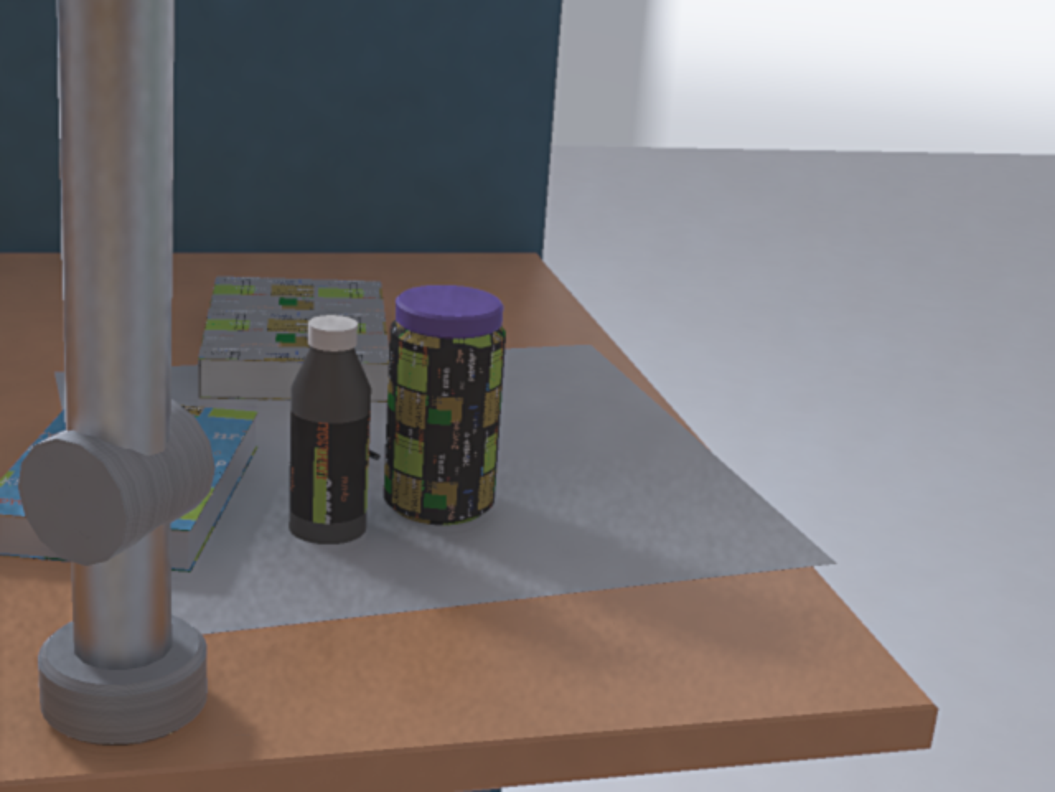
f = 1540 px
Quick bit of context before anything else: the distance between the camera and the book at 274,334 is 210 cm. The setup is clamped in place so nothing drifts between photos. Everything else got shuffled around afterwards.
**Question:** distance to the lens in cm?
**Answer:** The book at 274,334 is at a depth of 210 cm.

